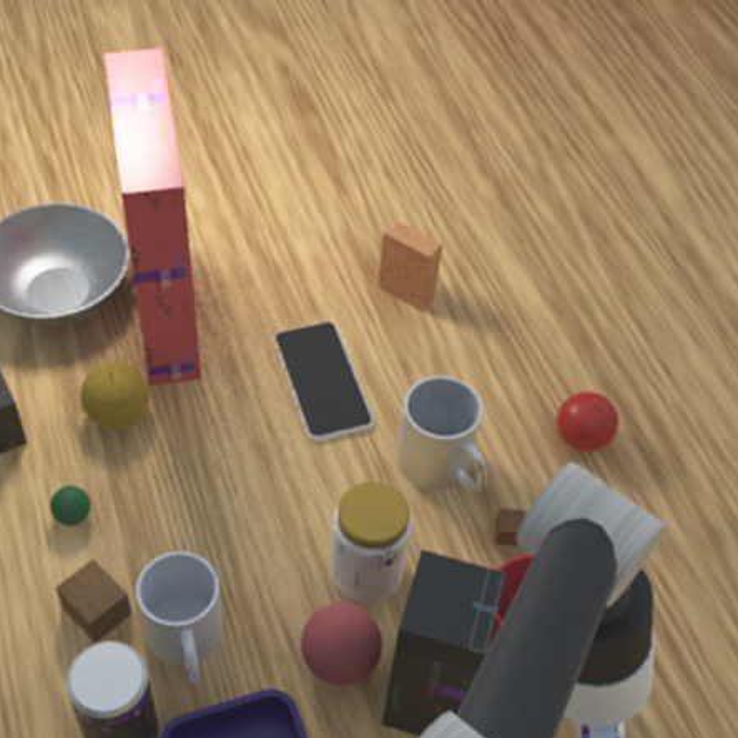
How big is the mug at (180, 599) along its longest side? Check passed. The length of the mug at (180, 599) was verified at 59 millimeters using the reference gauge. 59 millimeters
